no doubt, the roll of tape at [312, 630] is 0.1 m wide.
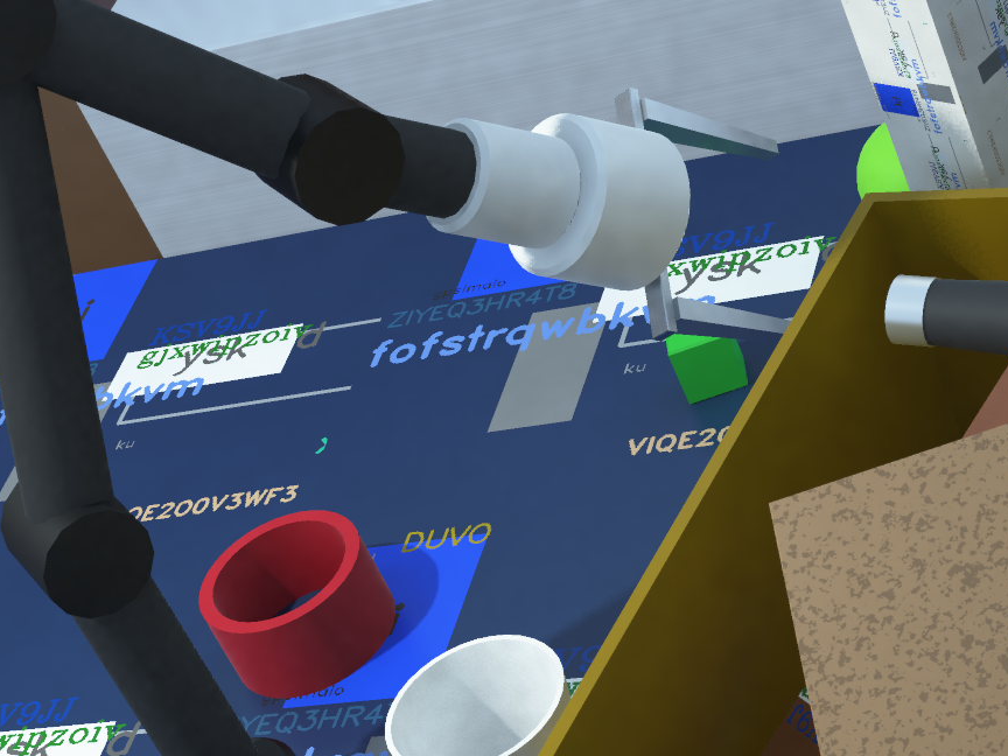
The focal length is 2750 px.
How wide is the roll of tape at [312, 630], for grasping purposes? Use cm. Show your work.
True span ≈ 10.0 cm (given)
No estimate is needed, so the answer is 10.0 cm.
